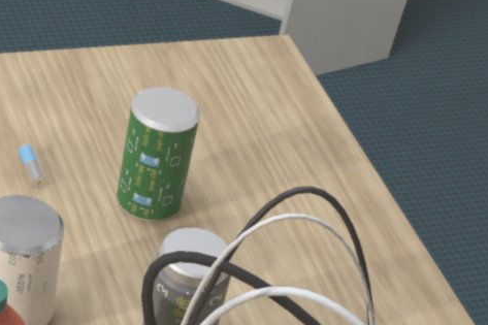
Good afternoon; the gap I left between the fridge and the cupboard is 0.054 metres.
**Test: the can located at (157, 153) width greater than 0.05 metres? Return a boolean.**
true

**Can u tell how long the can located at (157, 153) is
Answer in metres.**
about 0.13 metres

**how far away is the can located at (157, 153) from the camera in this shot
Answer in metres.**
about 1.27 metres

